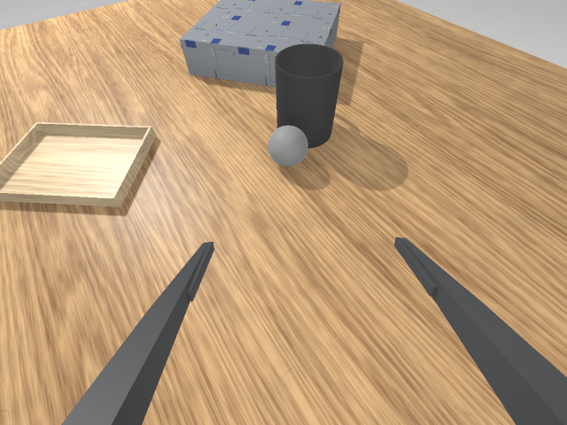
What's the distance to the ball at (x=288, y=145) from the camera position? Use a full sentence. The depth at the ball at (x=288, y=145) is 35.9 centimeters.
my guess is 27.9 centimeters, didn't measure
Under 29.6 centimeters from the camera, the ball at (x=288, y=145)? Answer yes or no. no
